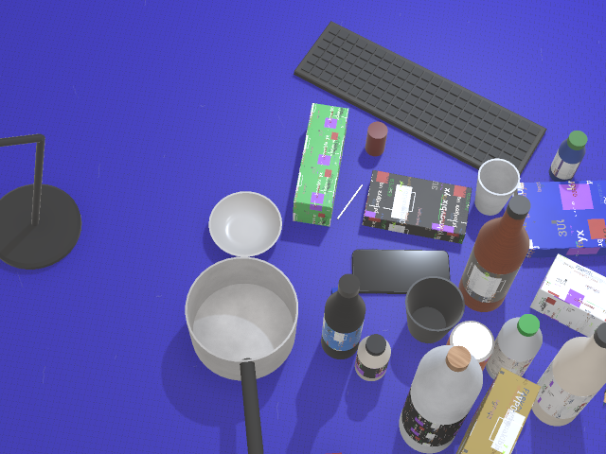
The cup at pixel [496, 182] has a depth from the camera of 1.8 m.
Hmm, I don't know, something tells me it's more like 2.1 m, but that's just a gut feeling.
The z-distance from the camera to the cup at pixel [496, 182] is 1.8 m.
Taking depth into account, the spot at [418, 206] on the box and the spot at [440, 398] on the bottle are 0.44 m apart.
